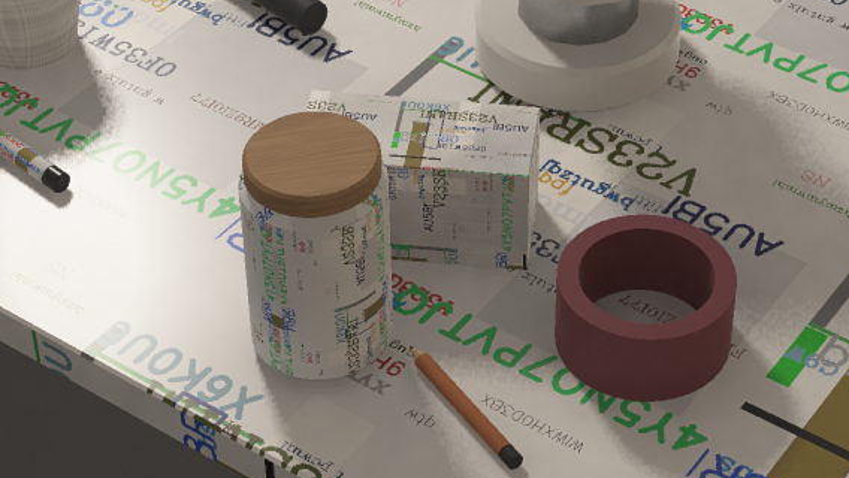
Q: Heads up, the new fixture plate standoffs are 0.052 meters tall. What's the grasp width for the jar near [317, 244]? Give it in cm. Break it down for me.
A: Distance from the camera ~ 115.4 cm
Opposite edges: (243, 248), (388, 242)
Size in the image = sqrt((388 - 243)**2 + (248 - 242)**2) = 145 px
Focal length ~ 2170 px
Actual size = distance from the camera * size in the image / focal length = 115.4 * 145 / 2170 = 7.7 cm
